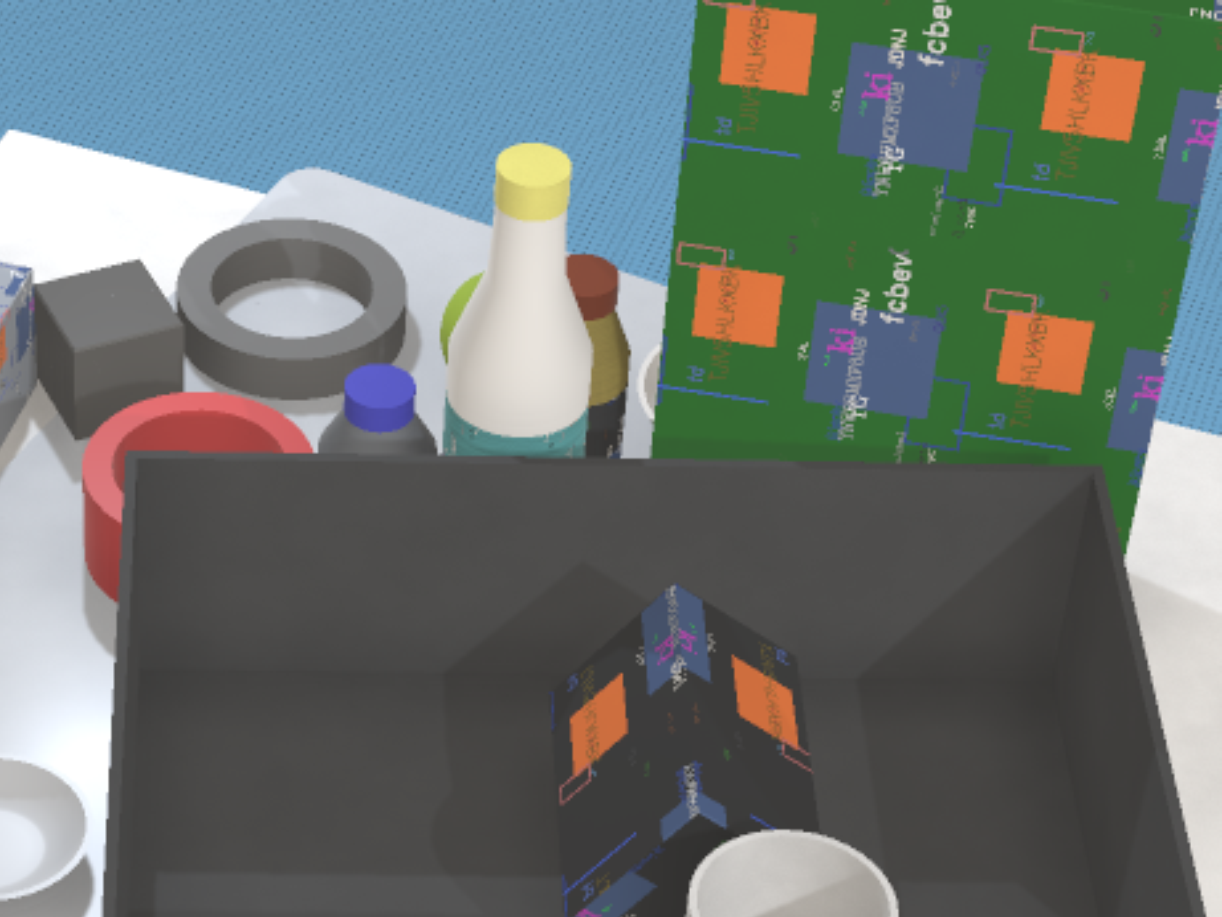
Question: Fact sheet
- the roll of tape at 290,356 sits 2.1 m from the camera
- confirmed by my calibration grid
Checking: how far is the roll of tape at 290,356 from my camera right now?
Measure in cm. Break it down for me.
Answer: Depth = 210.0 cm (from the question)
No estimate is needed, so the answer is 210.0 cm.
